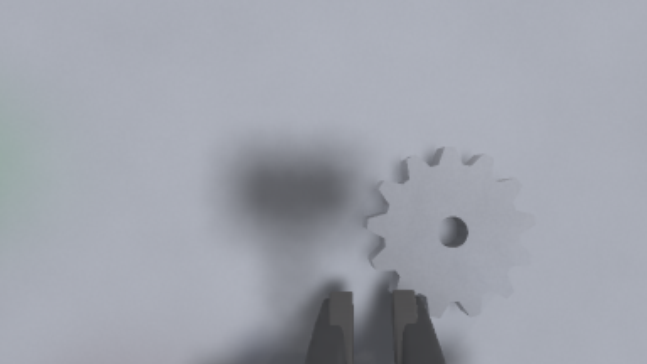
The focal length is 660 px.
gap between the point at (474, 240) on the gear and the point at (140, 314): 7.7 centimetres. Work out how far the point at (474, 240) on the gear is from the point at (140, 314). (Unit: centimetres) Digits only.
7.7
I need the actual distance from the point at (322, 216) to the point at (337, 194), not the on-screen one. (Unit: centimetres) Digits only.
0.6
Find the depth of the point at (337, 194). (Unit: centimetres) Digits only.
15.6
